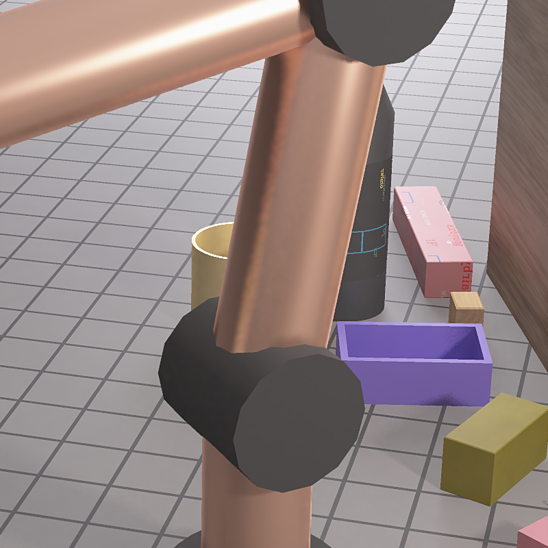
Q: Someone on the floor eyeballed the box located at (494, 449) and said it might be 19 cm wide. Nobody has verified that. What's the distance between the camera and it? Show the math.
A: Physical size ≈ 6.1 cm
Edges: (469, 418), (521, 478)
Size in the image = sqrt((521 - 469)^2 + (478 - 418)^2) = 79 px
Focal length ≈ 1830 px
Distance = focal length * physical size / size in the image = 1830 * 6.1 / 79 = 141.3 cm
